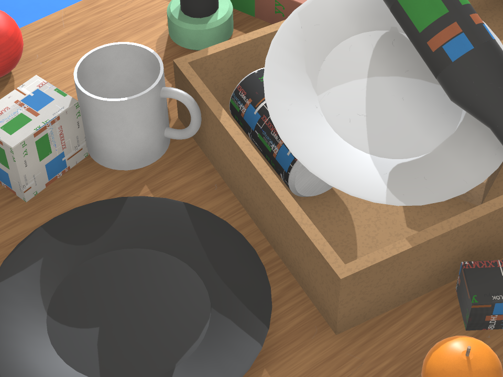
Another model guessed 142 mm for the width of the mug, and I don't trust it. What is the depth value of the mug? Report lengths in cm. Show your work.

True size ≈ 9.4 cm
Endpoints: (84, 132), (164, 78)
Size in pixels = sqrt((164 - 84)^2 + (132 - 78)^2) = 97 px
Focal length ≈ 1020 px
Distance from the camera = focal length * true size / size in pixels = 1020 * 9.4 / 97 = 98.8 cm
